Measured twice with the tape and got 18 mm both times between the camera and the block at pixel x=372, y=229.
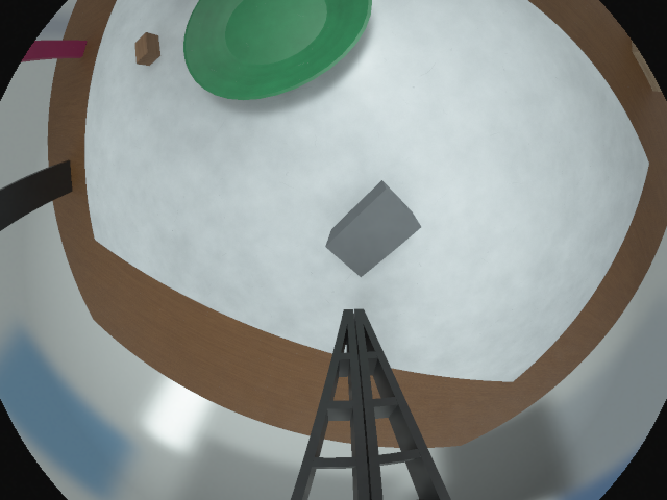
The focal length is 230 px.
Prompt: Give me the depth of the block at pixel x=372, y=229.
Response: I think there's been a mix-up: it looks like 18 cm, not 18 mm.

